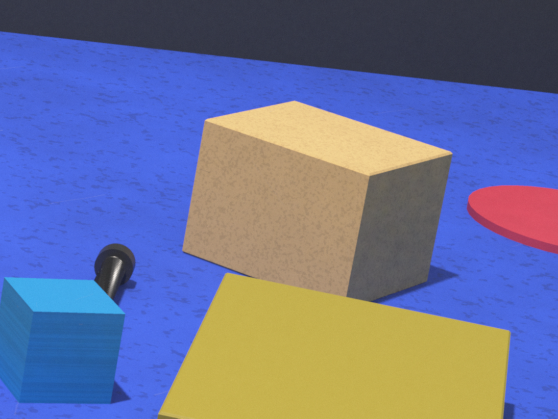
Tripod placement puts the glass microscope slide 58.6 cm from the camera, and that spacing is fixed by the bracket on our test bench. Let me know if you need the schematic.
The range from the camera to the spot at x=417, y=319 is 93.4 cm.
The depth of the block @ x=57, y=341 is 86.8 cm.
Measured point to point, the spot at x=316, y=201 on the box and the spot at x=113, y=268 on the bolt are 9.1 cm apart.
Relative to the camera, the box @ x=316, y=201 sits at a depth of 102.6 cm.
